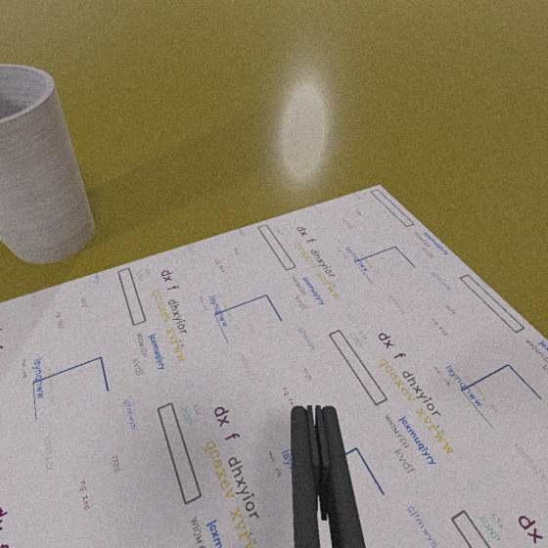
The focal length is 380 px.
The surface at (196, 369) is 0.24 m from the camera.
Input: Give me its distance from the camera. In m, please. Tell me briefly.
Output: It's 0.24 m away.
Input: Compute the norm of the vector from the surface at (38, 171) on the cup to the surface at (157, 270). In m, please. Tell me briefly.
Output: Straight line: 0.1 m.
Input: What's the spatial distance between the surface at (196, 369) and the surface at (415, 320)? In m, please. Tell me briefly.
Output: 0.15 m
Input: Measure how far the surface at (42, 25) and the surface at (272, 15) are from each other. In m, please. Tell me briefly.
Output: I get 0.4 m.
